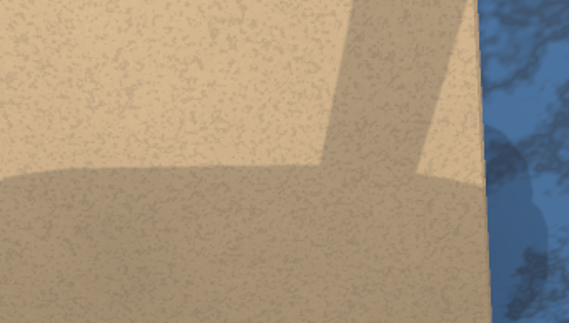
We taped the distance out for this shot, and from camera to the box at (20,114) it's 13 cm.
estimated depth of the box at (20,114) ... 13 cm.
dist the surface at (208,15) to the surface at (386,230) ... 6 cm.
